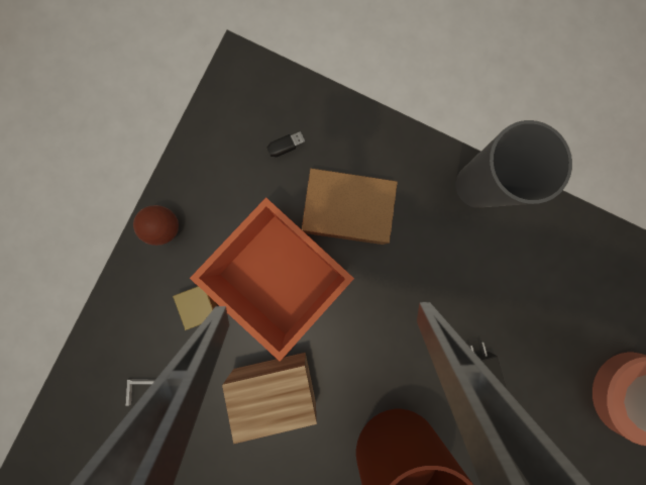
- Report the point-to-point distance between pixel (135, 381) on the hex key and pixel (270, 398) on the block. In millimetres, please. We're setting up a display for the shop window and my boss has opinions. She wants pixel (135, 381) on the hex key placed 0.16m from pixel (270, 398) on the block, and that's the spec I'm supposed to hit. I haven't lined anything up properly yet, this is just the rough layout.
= 145
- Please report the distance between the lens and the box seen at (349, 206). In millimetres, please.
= 311
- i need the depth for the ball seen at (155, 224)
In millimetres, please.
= 296
